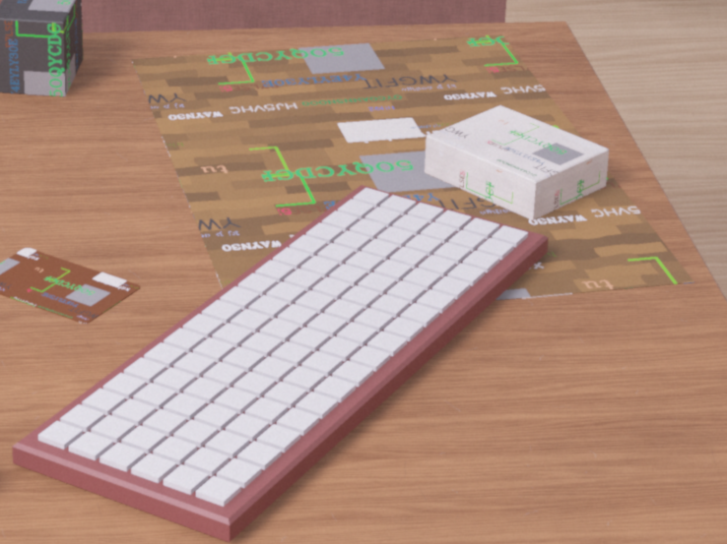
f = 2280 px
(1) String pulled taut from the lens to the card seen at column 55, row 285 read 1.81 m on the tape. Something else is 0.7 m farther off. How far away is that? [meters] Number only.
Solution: 2.51
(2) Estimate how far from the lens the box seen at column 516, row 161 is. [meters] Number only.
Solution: 1.95
